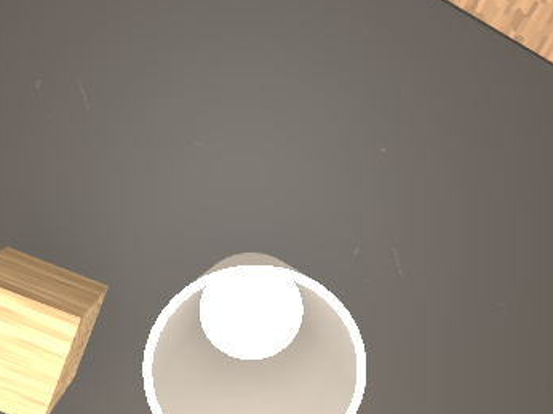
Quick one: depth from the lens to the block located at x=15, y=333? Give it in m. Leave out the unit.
0.221
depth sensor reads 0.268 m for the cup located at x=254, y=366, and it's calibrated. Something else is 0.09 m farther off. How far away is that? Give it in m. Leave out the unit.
0.358
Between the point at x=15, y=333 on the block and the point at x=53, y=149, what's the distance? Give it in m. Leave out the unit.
0.084
